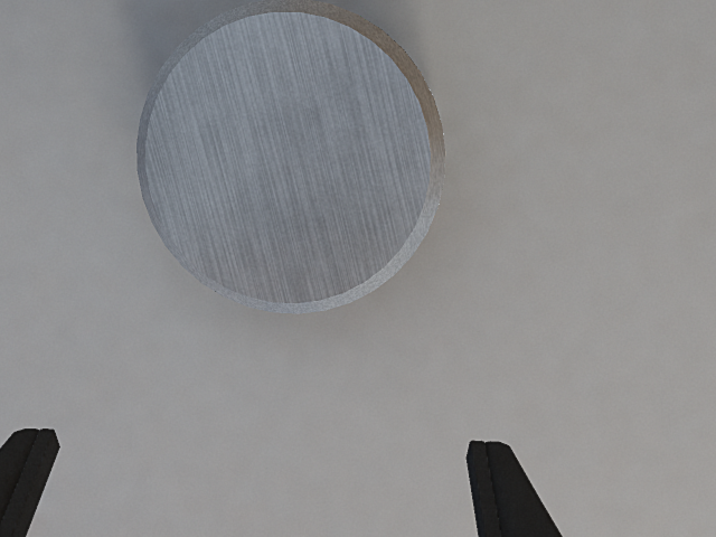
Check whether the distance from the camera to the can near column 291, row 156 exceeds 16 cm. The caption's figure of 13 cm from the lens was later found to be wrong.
Yes
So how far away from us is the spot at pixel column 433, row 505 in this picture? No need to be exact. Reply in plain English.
Maybe 25 cm.
